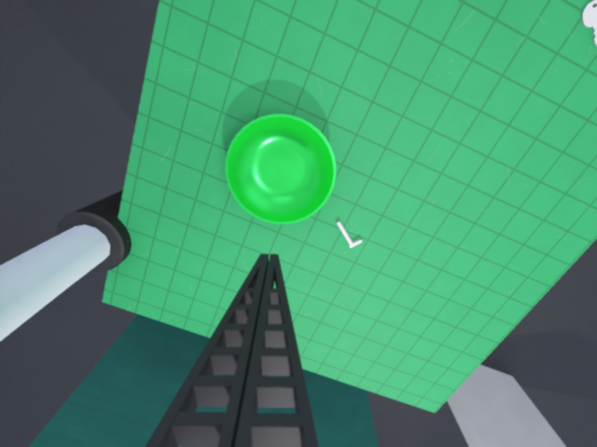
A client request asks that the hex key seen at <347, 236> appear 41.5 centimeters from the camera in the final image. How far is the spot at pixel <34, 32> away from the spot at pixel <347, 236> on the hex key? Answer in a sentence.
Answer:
As the crow flies, the spot at pixel <347, 236> on the hex key to the spot at pixel <34, 32> is 150.7 centimeters.
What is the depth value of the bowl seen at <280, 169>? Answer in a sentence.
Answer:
Seen from the camera, the bowl seen at <280, 169> lies at a depth of 35.1 centimeters.
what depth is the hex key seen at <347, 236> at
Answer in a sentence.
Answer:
The hex key seen at <347, 236> has a depth from the camera of 38.1 centimeters.
